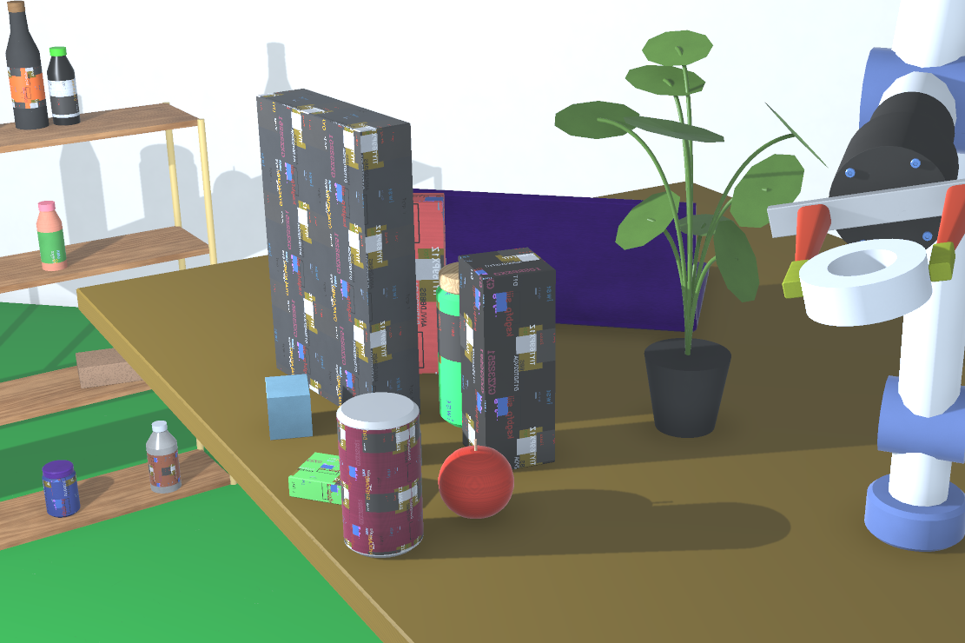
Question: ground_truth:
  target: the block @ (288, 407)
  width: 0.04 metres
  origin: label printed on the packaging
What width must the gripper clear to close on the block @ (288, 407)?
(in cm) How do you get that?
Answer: Physical size ≈ 4.0 cm (as stated)
Answer: 4.0 cm
